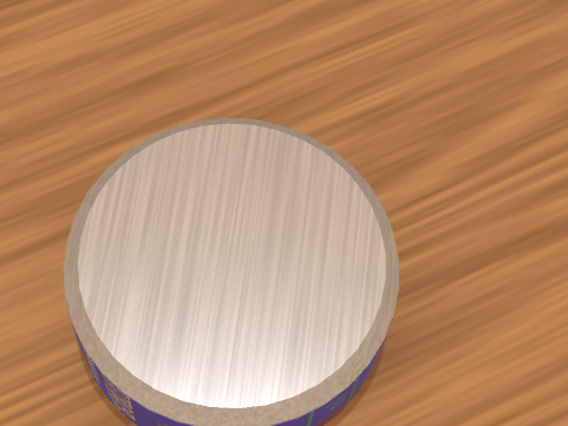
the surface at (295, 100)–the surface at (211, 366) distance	10.4 centimeters
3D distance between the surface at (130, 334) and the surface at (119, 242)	2.5 centimeters
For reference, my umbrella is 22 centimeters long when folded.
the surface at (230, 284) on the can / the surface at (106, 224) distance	3.5 centimeters
